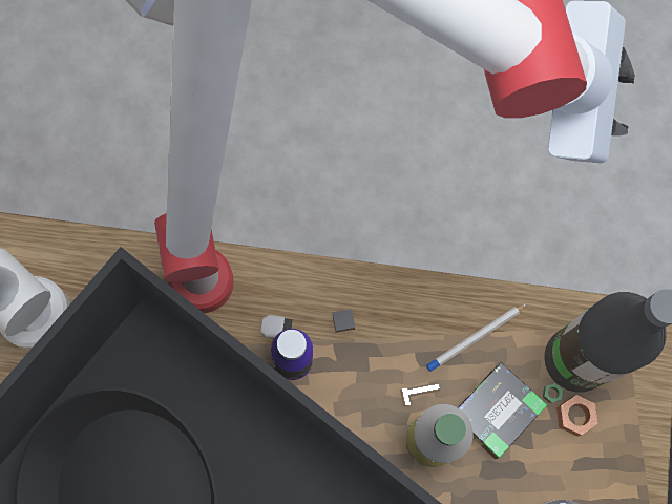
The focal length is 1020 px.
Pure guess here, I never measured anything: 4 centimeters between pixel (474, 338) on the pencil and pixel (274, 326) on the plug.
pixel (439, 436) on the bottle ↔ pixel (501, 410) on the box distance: 16 centimeters
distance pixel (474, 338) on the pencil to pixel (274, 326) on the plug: 23 centimeters
